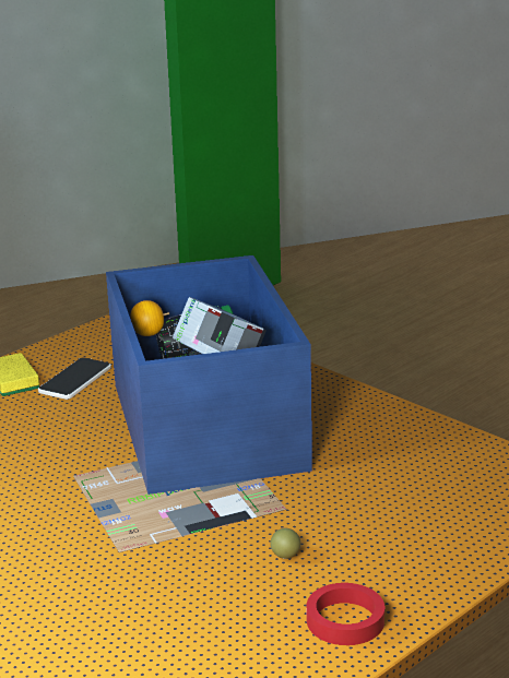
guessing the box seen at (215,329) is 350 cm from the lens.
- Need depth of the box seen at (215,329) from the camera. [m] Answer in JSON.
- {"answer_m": 2.05}
